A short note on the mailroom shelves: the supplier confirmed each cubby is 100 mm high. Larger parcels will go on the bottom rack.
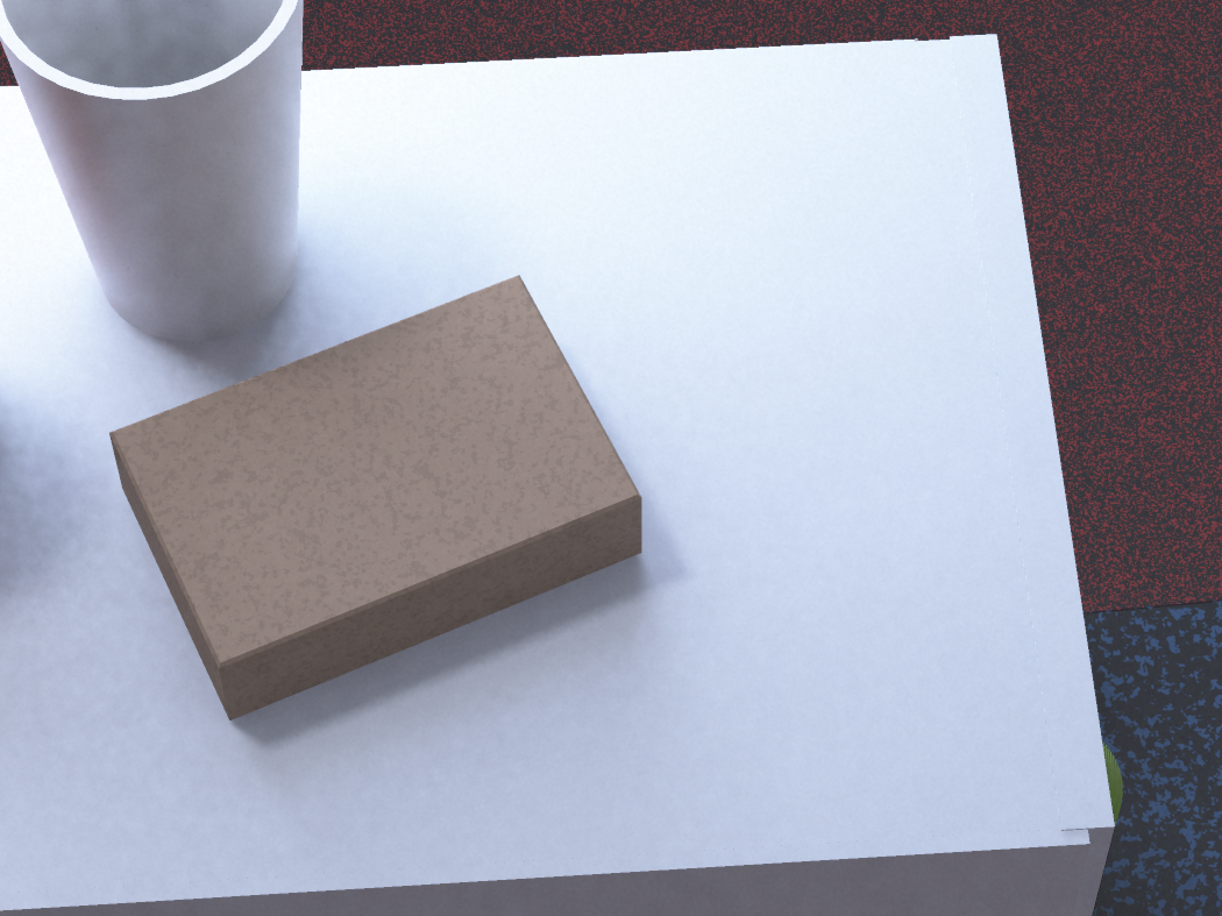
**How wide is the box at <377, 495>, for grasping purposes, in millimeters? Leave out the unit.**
70

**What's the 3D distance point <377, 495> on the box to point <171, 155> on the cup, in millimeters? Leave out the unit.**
87

